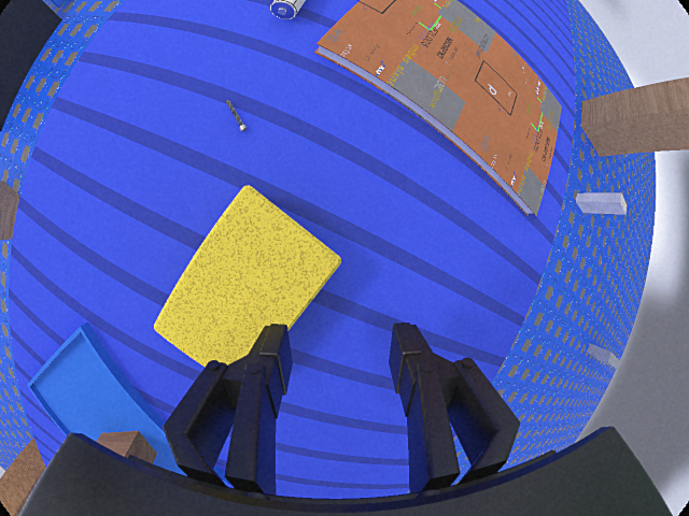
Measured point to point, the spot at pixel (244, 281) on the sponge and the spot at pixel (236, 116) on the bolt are 10.5 centimeters apart.
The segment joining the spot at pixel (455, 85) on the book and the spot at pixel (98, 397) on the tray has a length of 40.7 centimeters.
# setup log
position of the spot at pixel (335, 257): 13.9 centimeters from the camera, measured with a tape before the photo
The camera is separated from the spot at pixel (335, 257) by 13.9 centimeters.
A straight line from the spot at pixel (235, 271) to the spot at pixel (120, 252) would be 10.3 centimeters long.
